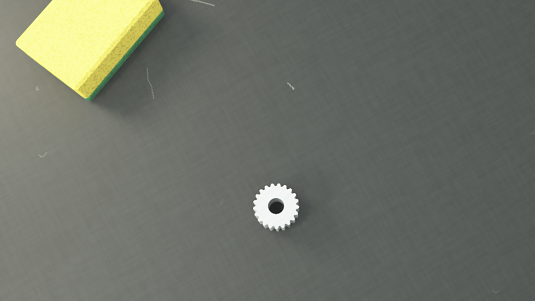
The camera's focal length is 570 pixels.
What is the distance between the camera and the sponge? 0.398 metres.
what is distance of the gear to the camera 0.388 metres.
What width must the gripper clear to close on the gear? 0.03 metres.
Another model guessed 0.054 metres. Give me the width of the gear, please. 0.03 metres.
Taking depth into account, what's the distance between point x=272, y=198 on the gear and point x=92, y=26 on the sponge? 0.174 metres.
